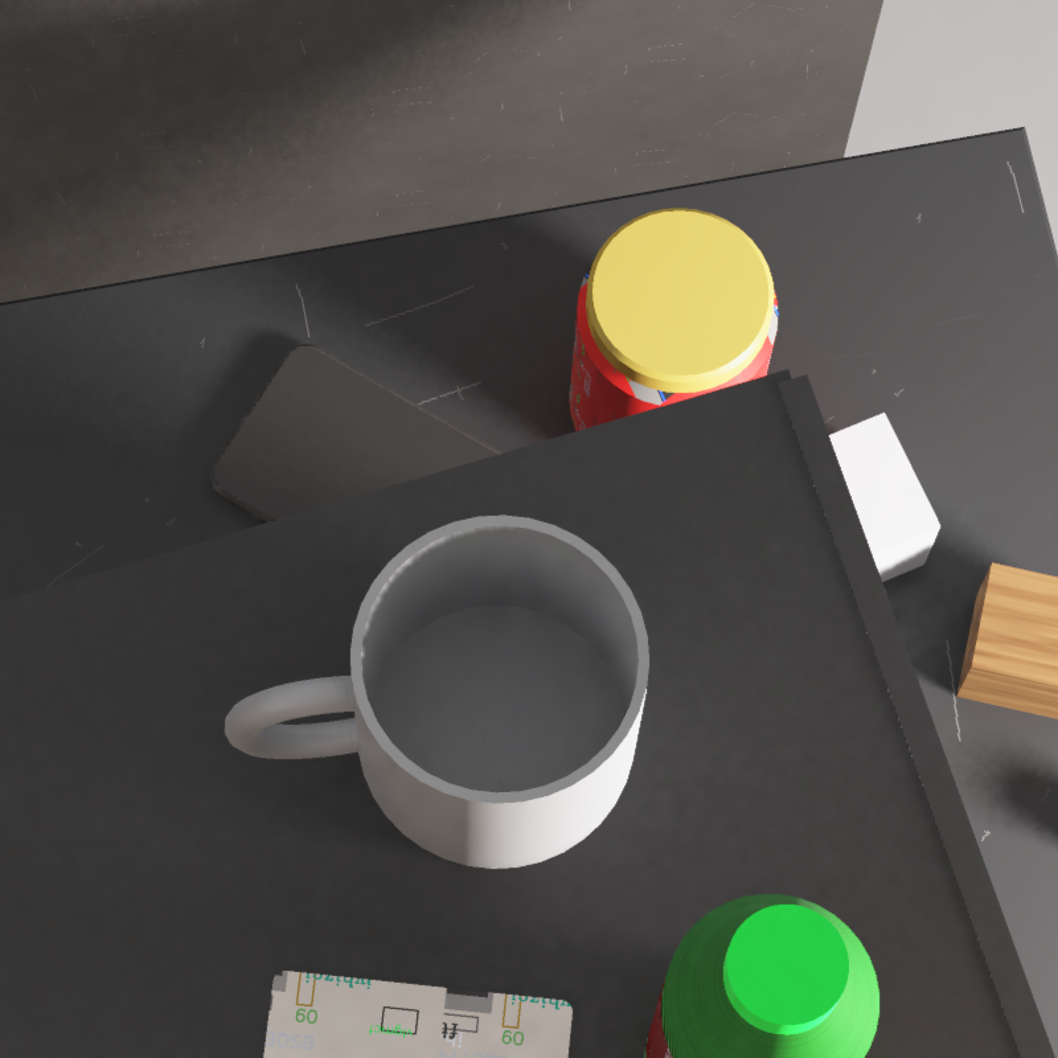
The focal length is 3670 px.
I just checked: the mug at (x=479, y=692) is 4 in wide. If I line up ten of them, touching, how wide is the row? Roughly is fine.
40 in
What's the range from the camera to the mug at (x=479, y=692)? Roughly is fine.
~50 in
